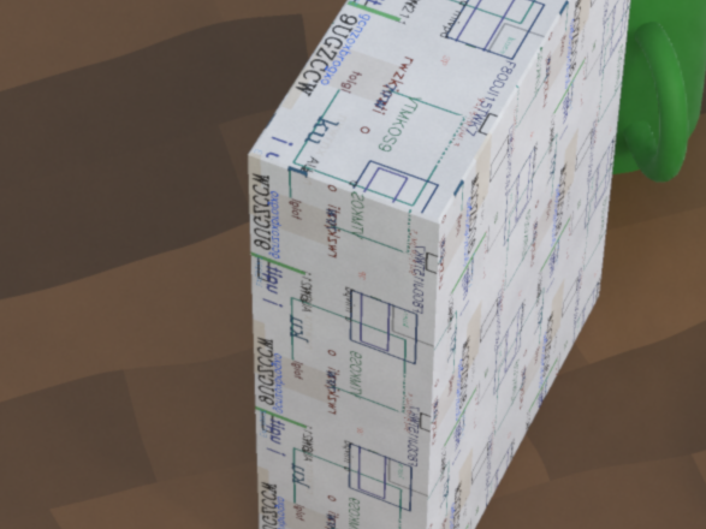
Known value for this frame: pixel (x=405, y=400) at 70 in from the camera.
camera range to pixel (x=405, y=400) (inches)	70
